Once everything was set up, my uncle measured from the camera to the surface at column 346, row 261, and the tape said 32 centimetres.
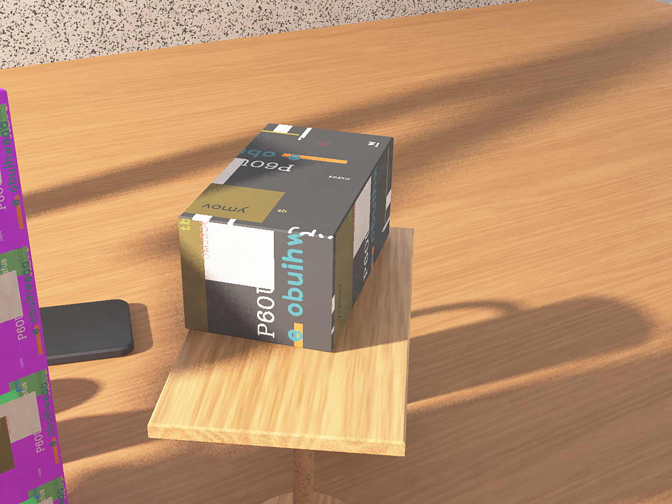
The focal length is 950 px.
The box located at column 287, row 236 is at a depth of 30 centimetres.
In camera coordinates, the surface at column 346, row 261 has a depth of 32 centimetres.
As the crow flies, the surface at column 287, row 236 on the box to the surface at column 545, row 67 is 76.3 centimetres.
